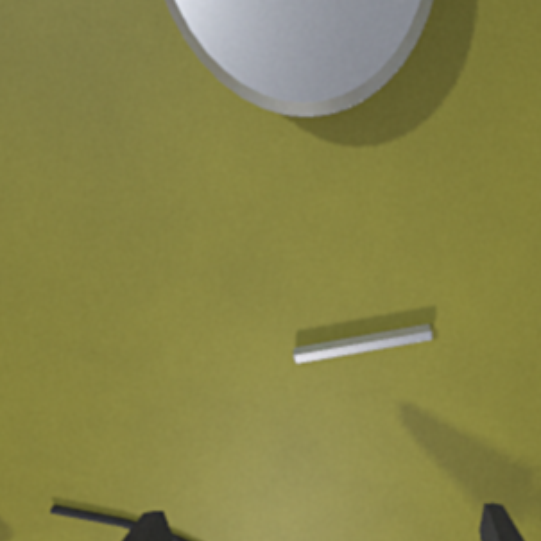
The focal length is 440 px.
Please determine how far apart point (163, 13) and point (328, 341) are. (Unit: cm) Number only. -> 14.6
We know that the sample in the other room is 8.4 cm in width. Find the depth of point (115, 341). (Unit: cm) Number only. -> 24.3
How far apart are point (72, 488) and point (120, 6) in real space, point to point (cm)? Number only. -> 25.8
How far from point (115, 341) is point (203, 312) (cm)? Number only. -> 5
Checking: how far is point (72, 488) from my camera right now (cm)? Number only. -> 28.5
